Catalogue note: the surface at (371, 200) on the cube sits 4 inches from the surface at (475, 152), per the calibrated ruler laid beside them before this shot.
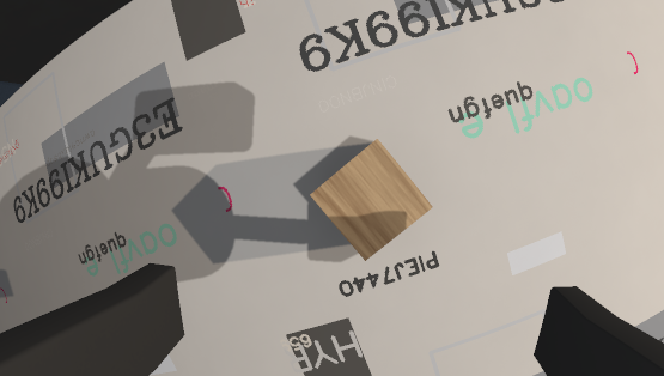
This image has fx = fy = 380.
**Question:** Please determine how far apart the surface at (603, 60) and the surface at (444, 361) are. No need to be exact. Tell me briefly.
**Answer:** Straight line: 12 inches.

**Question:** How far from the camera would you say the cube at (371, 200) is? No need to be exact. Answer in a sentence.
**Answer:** It's 9 inches away.

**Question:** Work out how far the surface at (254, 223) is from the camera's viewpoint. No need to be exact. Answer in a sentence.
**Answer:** It's 12 inches away.

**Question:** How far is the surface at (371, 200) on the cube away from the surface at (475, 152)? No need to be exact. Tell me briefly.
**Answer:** 4 inches

